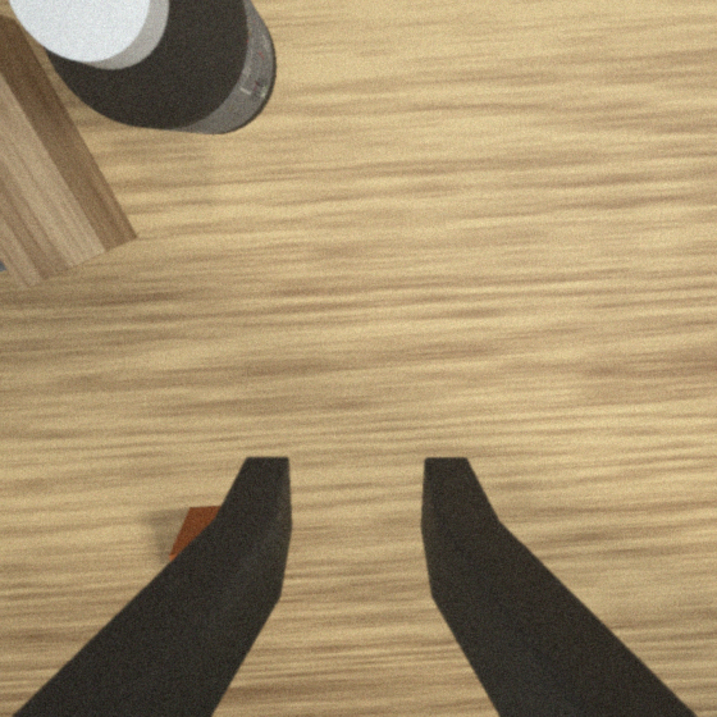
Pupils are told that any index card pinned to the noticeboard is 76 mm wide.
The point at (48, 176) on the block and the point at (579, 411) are 257 mm apart.
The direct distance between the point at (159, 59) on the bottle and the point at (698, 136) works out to 224 mm.
